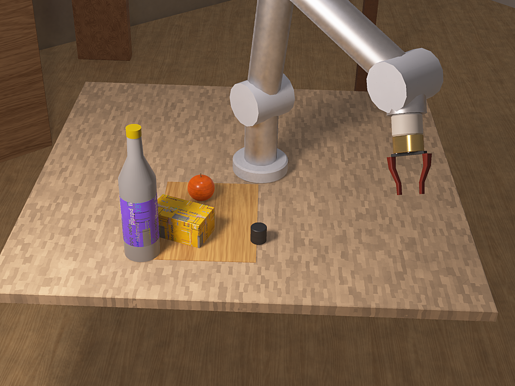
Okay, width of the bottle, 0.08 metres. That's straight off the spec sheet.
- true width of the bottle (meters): 0.08
